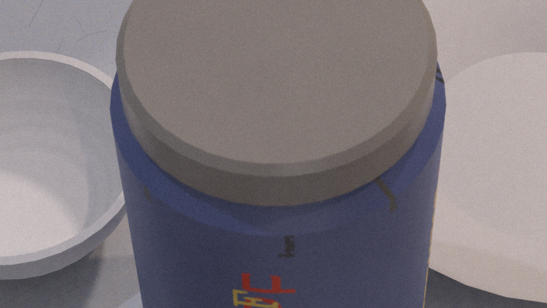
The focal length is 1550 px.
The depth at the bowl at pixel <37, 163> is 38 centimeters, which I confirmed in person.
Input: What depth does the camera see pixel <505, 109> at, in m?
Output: 0.387 m
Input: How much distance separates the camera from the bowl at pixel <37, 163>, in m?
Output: 0.38 m
